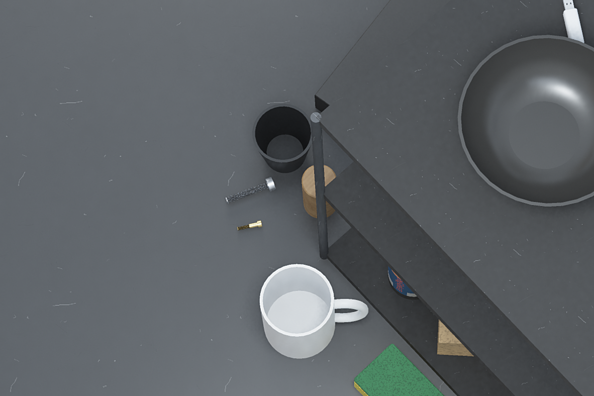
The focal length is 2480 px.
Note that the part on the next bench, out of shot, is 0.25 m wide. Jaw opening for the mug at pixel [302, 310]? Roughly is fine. 0.1 m.
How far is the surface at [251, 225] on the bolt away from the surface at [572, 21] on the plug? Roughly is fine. 0.6 m.
